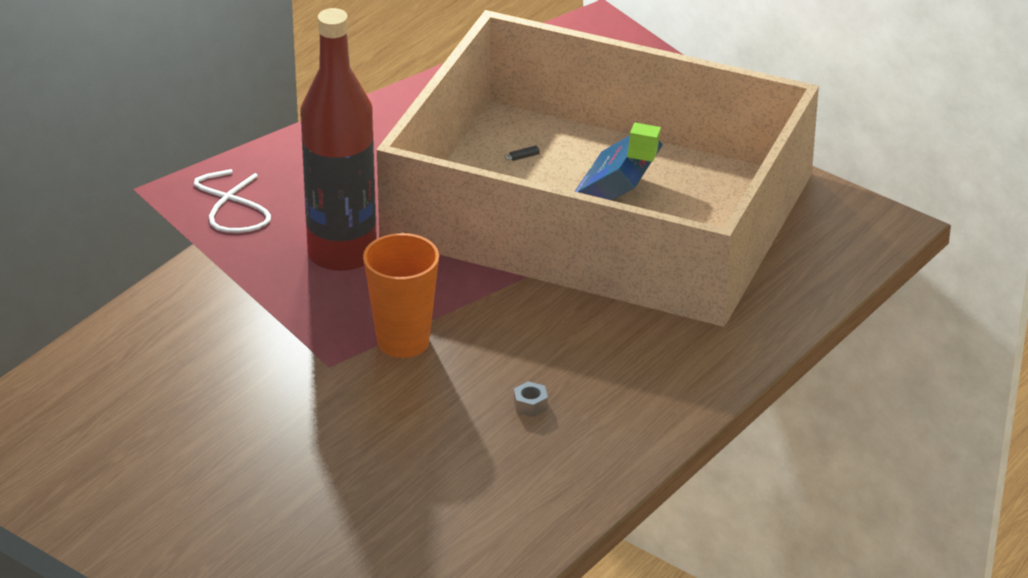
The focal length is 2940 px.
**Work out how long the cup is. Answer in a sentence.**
The span of the cup along its longest direction is 0.13 metres.

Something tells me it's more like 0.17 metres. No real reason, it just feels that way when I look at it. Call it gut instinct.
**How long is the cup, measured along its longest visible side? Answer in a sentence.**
The true length of the cup, not its pixel size, is 0.13 metres.

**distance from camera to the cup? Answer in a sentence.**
Seen from the camera, the cup lies at a depth of 3 metres.

